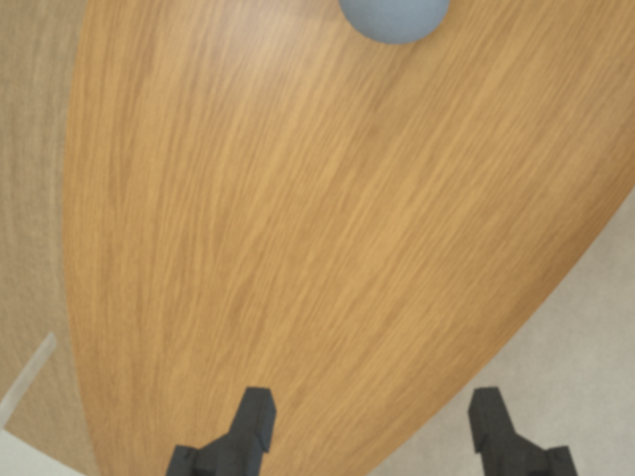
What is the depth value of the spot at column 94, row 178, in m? 0.359 m
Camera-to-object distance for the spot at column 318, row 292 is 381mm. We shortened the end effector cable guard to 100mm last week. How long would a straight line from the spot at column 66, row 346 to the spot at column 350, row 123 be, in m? 2.263 m
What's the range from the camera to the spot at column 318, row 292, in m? 0.381 m
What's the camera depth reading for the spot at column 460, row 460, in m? 0.701 m
